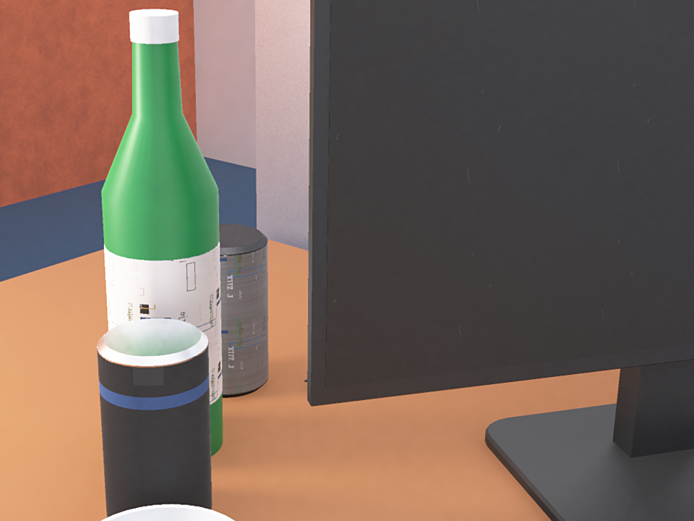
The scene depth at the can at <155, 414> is 0.68 m.
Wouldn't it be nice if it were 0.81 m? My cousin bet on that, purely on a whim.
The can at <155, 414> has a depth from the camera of 0.68 m.
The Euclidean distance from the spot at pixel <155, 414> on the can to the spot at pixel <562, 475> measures 0.28 m.
